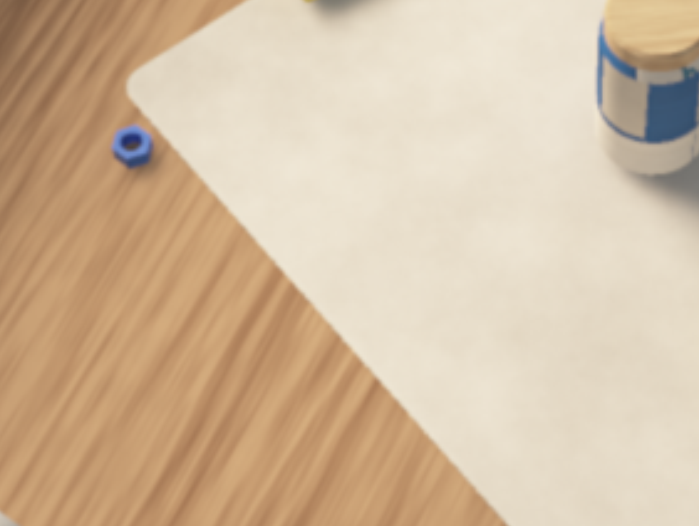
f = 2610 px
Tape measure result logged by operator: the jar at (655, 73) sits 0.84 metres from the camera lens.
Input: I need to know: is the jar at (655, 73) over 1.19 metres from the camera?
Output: No.
